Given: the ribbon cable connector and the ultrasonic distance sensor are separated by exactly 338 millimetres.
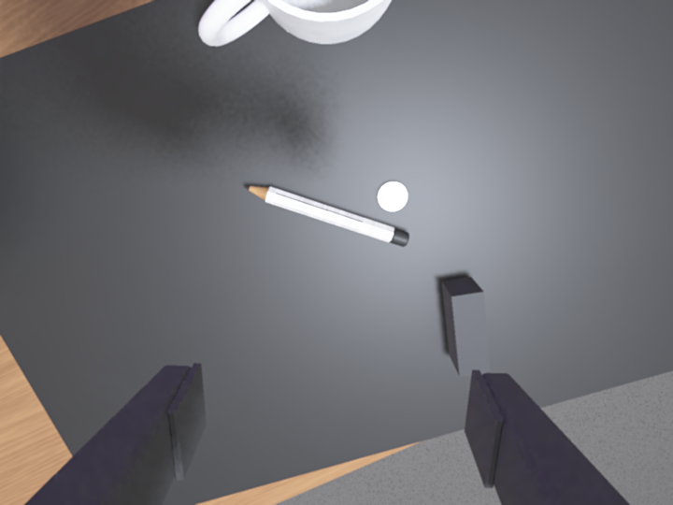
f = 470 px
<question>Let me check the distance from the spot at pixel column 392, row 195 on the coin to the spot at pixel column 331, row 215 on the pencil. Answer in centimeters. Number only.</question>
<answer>4.3</answer>
